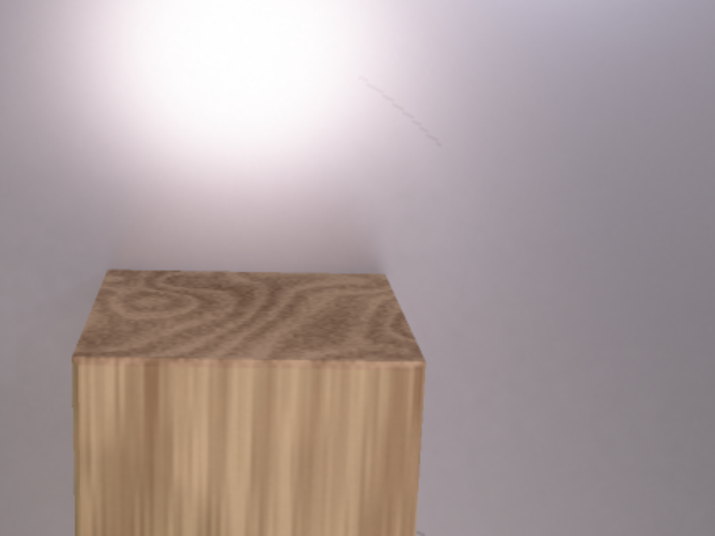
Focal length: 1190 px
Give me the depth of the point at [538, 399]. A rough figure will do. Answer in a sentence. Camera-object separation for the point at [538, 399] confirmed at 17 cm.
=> You said it's 17 cm.
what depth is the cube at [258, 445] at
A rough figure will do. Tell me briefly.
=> 13 cm from the camera.
